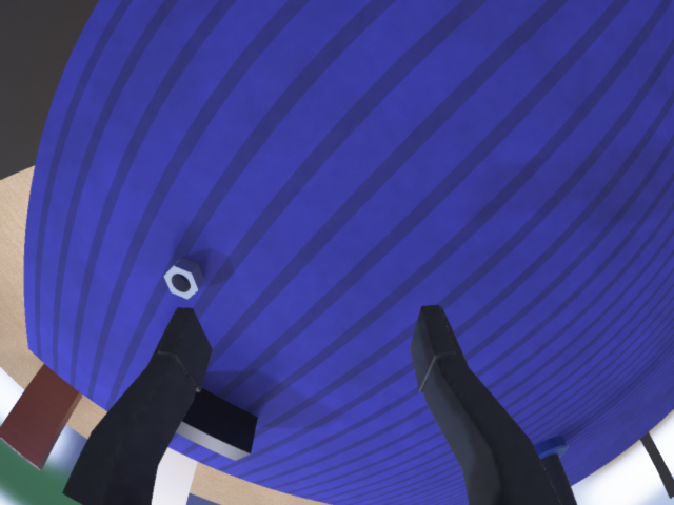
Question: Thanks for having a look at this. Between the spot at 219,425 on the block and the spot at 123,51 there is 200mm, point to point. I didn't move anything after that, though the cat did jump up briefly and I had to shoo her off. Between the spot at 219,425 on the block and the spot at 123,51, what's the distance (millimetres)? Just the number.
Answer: 200

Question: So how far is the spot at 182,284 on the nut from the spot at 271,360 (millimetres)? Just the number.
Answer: 61

